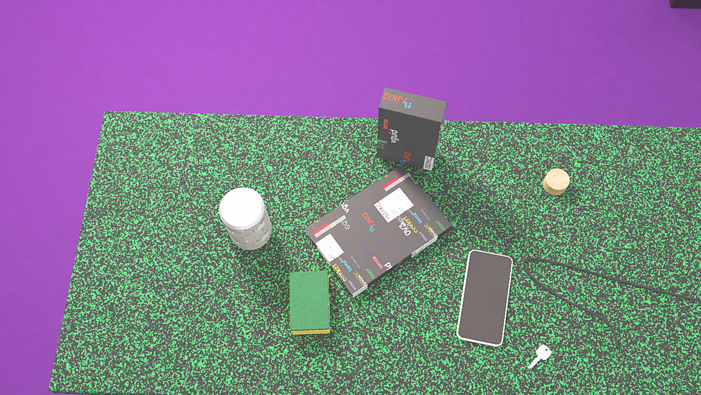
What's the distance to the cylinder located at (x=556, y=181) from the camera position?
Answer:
1.24 m
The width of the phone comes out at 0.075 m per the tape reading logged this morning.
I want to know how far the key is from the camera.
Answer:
1.141 m
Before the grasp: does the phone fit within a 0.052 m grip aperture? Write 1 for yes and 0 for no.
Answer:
0
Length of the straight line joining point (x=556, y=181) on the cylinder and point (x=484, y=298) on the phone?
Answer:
0.247 m
